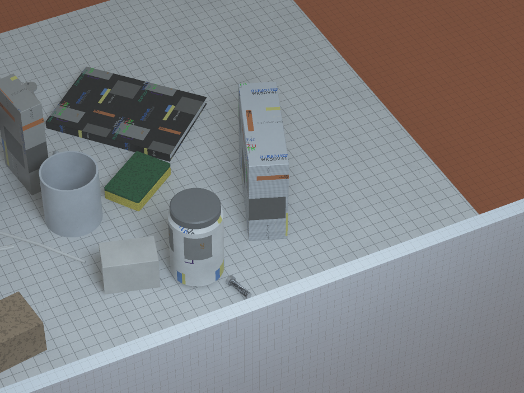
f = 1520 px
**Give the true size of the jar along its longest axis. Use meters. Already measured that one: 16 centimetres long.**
0.16 m.

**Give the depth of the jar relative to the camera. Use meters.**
2.33 m.

